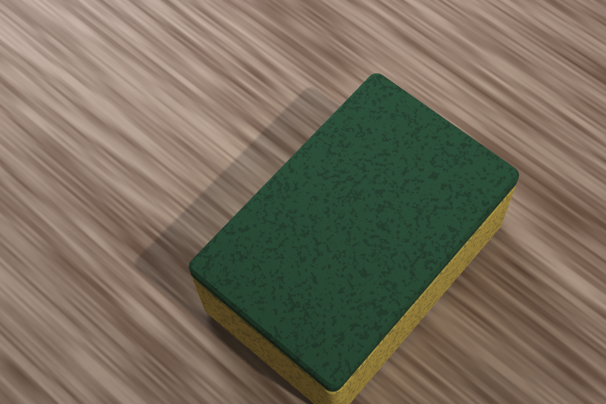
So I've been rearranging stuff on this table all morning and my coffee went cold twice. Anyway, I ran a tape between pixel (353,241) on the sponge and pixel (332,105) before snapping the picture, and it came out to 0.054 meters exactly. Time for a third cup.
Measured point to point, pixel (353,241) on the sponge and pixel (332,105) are 0.054 meters apart.
